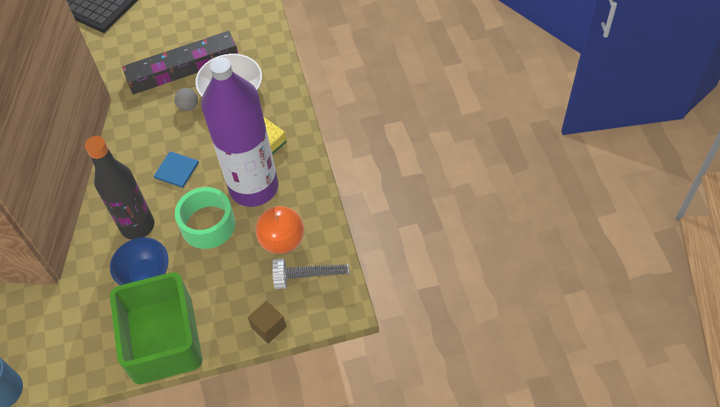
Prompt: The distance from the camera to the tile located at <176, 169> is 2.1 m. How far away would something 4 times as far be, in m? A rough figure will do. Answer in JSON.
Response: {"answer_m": 8.4}

